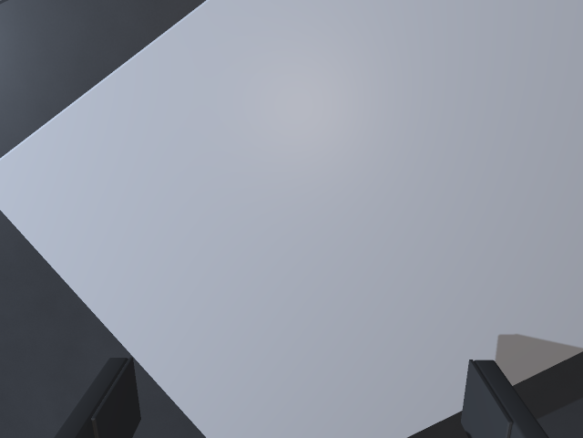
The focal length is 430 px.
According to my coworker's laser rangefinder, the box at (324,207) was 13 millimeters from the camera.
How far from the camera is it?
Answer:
About 183 millimeters, going by the photo. Is 13 millimeters a typo?
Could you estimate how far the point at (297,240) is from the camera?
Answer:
188 millimeters from the camera.
